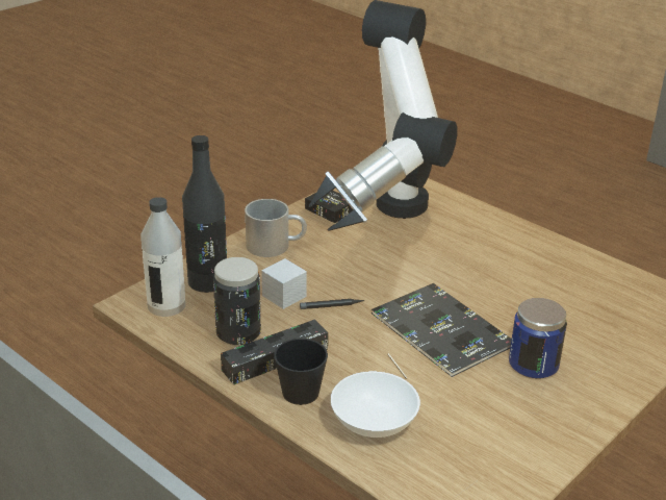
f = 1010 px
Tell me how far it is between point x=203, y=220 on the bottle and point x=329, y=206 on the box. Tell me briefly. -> Around 15 inches, point to point.
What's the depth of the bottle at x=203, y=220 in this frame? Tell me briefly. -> Roughly 71 inches.
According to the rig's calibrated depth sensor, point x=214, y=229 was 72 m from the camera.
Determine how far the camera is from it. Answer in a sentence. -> Roughly 72 inches. The 72 m figure must have the wrong number or unit.
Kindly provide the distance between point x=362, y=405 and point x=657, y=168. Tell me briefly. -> ~94 inches
